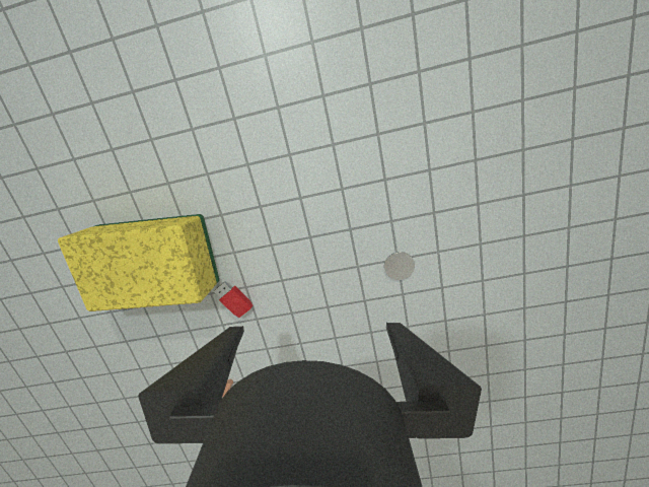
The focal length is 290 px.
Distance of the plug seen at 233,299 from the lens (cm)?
26.3
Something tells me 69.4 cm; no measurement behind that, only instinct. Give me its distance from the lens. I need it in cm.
26.3
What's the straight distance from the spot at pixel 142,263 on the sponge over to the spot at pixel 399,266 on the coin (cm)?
20.3
